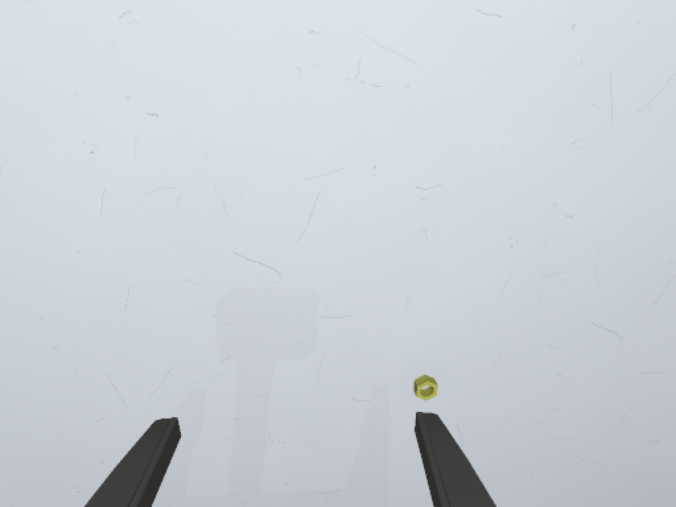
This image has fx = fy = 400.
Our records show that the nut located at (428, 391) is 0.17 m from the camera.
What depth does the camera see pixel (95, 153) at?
0.13 m
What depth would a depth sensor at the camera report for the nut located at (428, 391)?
0.17 m
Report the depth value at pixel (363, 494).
0.19 m
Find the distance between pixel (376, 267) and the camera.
0.15 m
